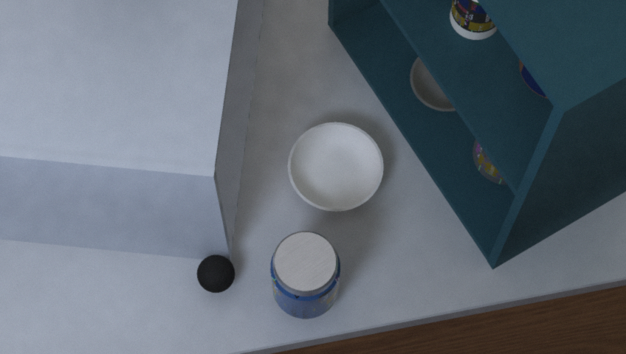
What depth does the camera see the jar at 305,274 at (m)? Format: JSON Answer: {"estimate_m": 1.269}
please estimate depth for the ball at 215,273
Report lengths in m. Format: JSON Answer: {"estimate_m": 1.328}
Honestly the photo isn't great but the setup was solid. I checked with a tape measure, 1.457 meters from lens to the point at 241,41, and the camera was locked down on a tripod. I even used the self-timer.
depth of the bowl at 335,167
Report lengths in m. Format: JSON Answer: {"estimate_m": 1.408}
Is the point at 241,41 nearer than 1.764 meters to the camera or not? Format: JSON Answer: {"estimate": true}
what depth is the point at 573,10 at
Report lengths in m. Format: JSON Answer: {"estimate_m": 1.015}
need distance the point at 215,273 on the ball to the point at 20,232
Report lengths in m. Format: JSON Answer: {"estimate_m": 0.212}
